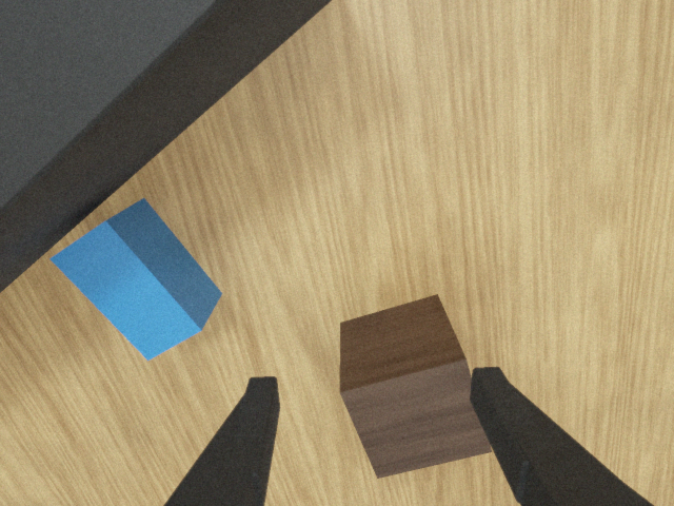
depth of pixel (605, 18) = 14.5 centimeters
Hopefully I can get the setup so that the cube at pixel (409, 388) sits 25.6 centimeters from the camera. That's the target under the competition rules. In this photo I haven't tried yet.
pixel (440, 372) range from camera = 14.7 centimeters
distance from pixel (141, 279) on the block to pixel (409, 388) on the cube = 10.8 centimeters
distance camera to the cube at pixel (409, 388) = 15 centimeters
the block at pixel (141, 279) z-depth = 15.3 centimeters
